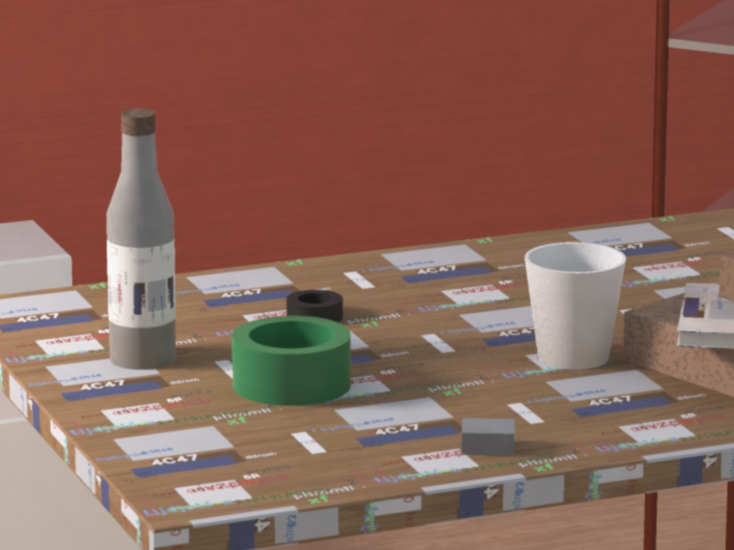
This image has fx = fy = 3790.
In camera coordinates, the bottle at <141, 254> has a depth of 3.37 m.
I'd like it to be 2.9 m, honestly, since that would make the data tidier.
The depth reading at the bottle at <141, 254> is 3.37 m.
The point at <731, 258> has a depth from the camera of 3.38 m.
